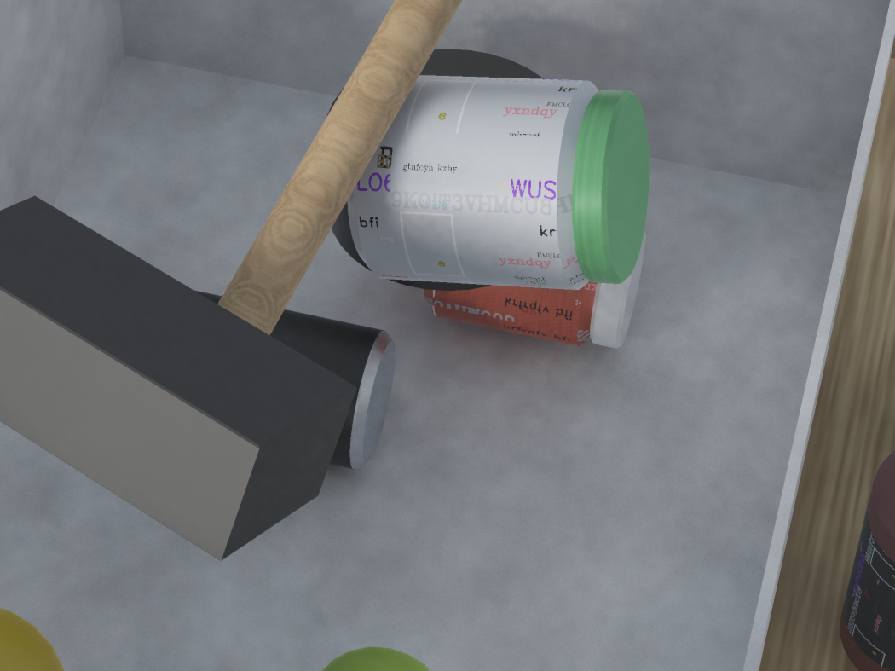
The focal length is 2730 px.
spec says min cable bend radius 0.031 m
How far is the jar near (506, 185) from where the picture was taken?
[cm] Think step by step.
True size: about 8.7 cm
Opposite edges: (493, 284), (504, 78)
Size in the image = sqrt((504 - 493)^2 + (284 - 78)^2) = 206 px
Depth = focal length * true size / size in the image = 2730 * 8.7 / 206 = 115.3 cm
